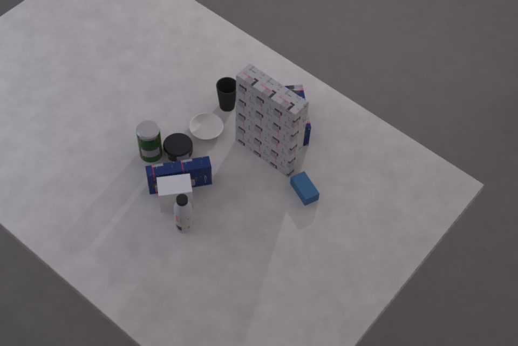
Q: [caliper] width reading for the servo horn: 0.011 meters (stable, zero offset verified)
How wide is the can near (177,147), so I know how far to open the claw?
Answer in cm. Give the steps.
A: Depth ~ 221.2 cm
Edge pixels: (163, 147), (192, 147)
Size in the image = 192 - 163 = 29 px
Focal length ~ 770 px
Actual size = depth * size in the image / focal length = 221.2 * 29 / 770 = 8.3 cm
